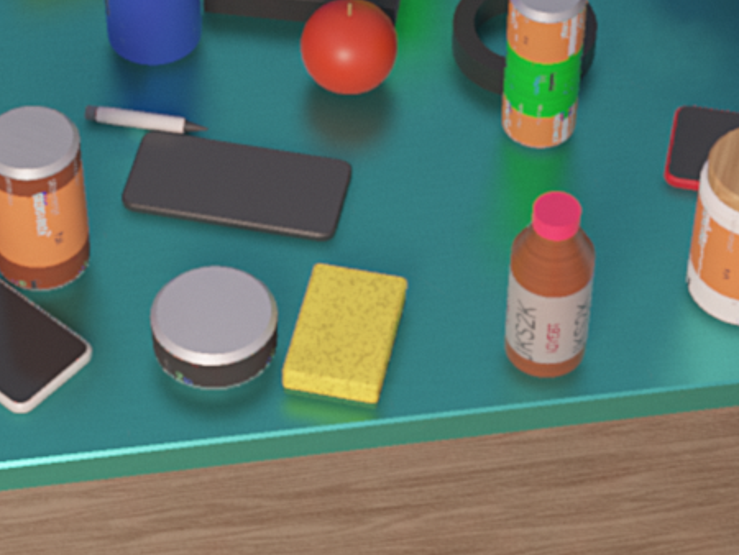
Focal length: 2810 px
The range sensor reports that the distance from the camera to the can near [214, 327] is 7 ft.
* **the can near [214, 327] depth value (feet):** 7
